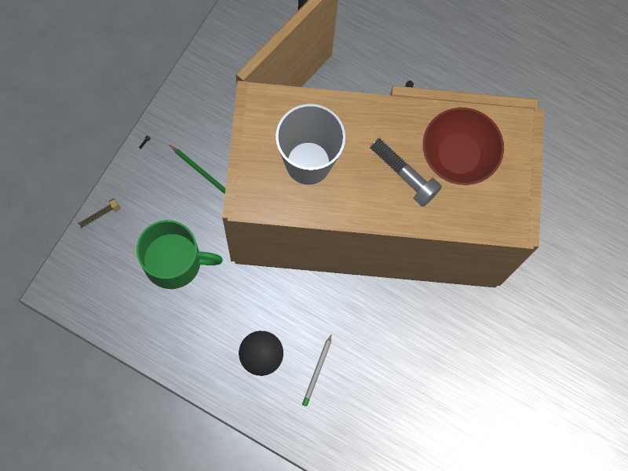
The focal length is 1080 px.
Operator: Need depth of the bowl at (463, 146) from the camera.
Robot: 1.4 m
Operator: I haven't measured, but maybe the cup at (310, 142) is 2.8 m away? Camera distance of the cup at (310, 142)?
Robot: 1.4 m
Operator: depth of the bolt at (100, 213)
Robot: 1.7 m
